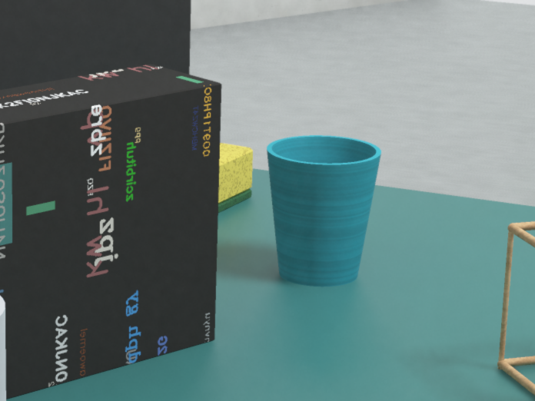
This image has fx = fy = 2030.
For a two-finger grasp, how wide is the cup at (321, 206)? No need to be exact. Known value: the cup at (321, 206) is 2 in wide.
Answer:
2 in
